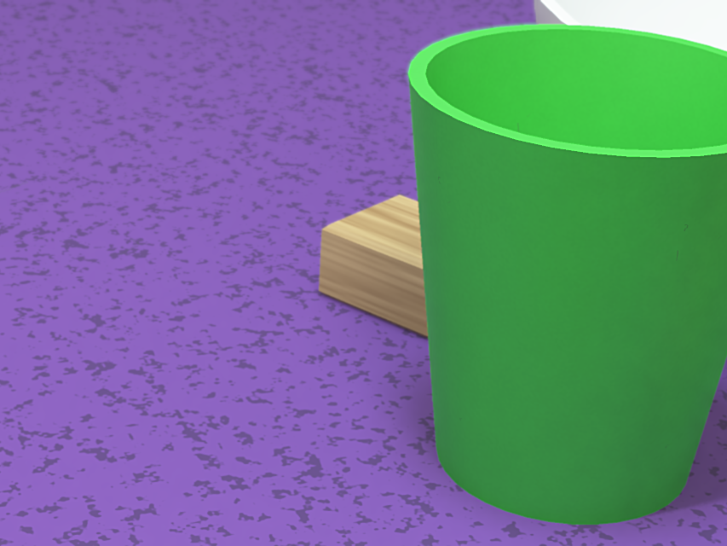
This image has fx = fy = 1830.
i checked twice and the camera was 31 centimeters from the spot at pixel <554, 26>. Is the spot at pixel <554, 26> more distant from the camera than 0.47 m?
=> No.
